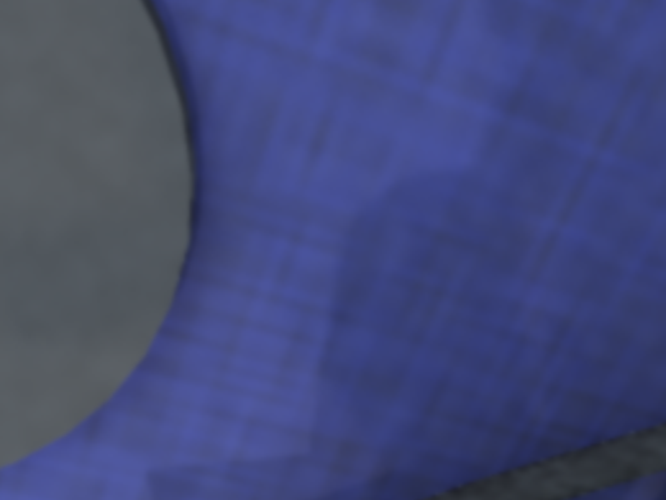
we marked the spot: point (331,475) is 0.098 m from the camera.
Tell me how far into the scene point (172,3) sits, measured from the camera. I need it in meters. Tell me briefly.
0.074 m from the camera.
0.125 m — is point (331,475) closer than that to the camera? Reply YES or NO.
YES.
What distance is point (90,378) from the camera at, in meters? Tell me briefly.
0.087 m.
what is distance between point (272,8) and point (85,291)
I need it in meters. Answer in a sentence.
It comes to 0.031 m.
